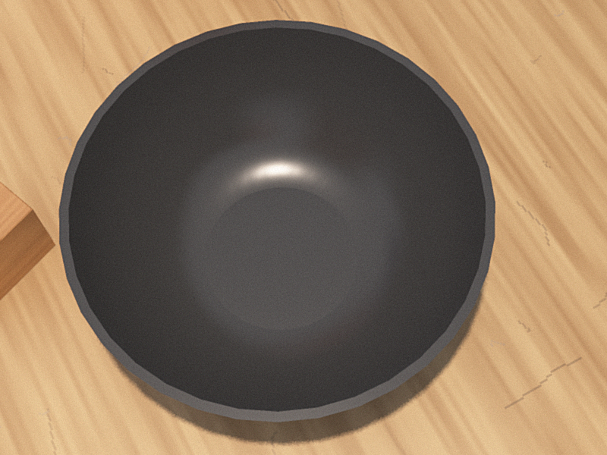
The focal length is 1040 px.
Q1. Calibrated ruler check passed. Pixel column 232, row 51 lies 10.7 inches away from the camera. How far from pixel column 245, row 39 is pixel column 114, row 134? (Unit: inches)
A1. Straight line: 1.6 inches.

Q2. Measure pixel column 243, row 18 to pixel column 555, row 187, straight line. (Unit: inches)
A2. I get 4.1 inches.

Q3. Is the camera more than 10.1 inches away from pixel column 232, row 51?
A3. Yes.

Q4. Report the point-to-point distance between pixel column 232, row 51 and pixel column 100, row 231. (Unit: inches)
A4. 2.3 inches

